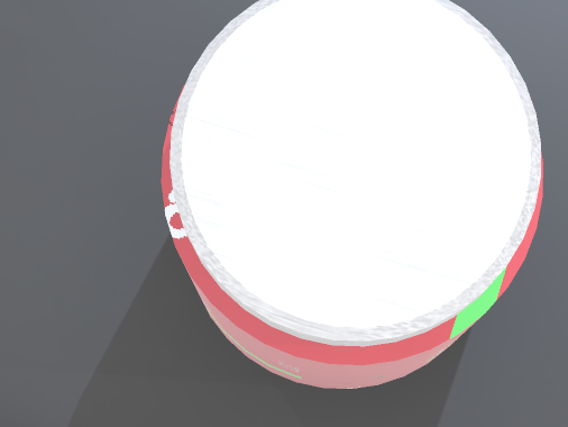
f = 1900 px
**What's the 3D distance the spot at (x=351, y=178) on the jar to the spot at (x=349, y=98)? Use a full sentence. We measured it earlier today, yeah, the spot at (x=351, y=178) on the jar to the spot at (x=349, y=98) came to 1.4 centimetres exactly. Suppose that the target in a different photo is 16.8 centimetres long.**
Measured in 3D, the distance from the spot at (x=351, y=178) on the jar to the spot at (x=349, y=98) is 1.4 centimetres.

